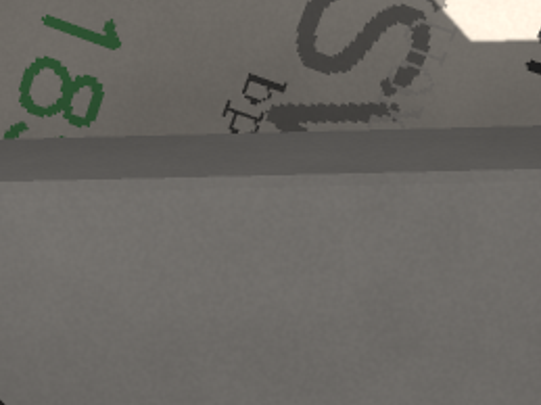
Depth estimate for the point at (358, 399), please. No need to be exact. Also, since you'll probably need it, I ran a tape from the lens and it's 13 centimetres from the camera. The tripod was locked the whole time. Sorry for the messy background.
I'll go with the given 13 centimetres.
